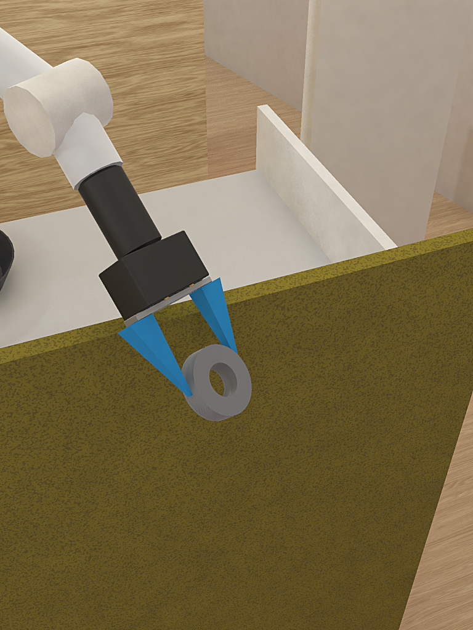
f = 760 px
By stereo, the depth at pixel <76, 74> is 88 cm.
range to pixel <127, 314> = 88 cm.
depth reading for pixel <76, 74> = 88 cm.
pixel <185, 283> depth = 90 cm.
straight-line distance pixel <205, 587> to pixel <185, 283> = 76 cm.
